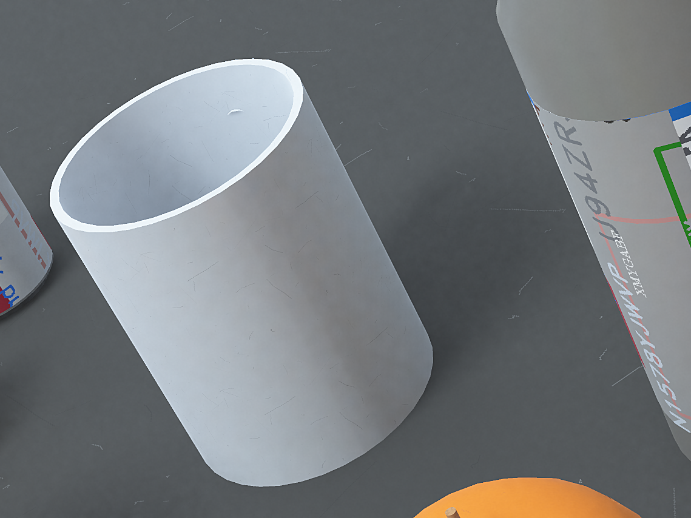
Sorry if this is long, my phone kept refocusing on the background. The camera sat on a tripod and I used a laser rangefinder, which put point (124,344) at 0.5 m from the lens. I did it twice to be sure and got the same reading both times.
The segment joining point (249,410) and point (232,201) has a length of 0.05 m.
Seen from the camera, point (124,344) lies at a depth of 0.5 m.
